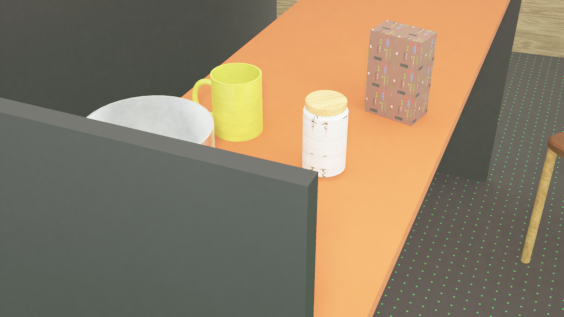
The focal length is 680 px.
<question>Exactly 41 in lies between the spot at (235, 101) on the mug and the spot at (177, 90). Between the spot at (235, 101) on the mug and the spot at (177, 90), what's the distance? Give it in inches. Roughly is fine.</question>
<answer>41 in.</answer>
